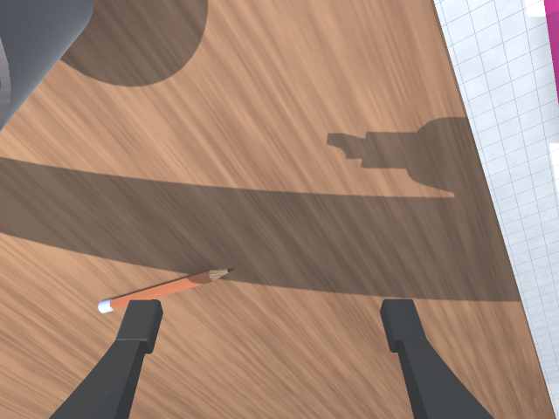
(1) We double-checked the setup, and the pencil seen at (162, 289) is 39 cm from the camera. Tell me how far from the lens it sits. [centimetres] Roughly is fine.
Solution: 39 cm
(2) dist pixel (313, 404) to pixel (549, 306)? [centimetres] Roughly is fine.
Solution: 155 cm
